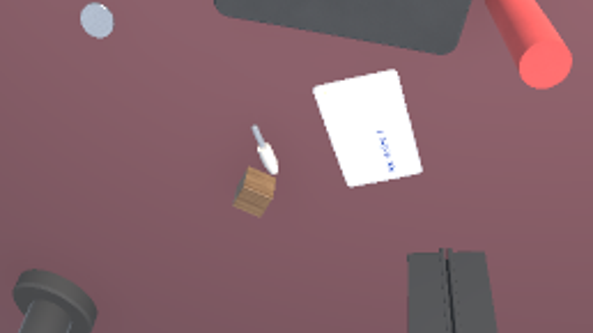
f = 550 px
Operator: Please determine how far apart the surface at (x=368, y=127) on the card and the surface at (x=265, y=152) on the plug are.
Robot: 7.1 centimetres.
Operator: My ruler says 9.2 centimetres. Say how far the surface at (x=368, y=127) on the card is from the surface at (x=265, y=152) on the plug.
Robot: 9.2 centimetres.
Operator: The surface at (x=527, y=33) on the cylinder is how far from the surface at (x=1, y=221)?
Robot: 60.4 centimetres.
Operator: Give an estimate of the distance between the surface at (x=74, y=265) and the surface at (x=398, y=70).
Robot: 45.9 centimetres.
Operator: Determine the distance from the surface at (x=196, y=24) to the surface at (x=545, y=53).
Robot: 26.2 centimetres.
